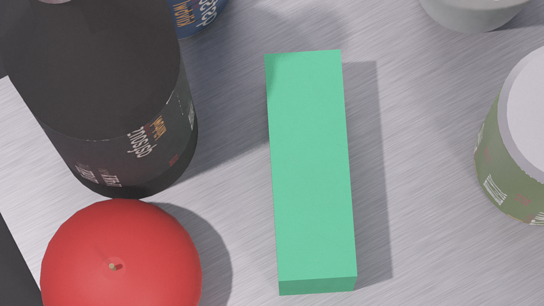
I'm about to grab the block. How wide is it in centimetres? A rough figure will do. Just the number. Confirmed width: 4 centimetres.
4
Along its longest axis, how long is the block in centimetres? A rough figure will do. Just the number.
13
